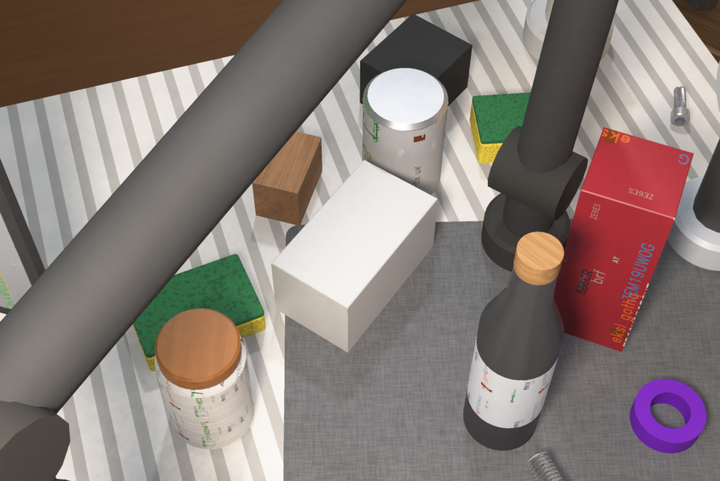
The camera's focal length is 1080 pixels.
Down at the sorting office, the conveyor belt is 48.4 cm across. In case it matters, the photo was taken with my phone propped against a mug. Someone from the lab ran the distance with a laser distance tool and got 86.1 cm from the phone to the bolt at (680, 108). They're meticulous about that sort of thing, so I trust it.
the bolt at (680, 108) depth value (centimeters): 86.1
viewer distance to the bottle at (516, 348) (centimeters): 60.6
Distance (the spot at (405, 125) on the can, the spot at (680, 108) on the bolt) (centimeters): 25.1
